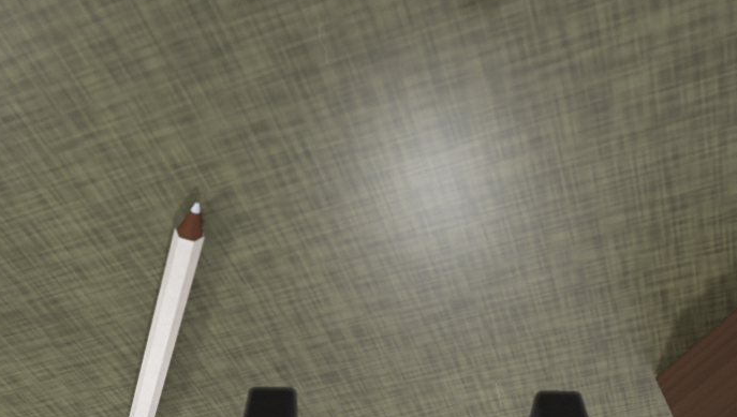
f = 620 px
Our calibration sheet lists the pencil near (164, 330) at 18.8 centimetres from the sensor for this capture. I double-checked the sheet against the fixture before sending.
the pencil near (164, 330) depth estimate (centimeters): 18.8
